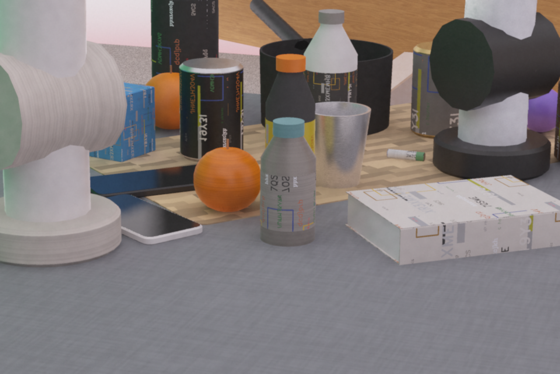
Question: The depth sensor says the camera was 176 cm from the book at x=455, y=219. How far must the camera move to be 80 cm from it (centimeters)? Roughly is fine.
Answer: 96

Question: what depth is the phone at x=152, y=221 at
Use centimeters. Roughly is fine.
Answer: 186

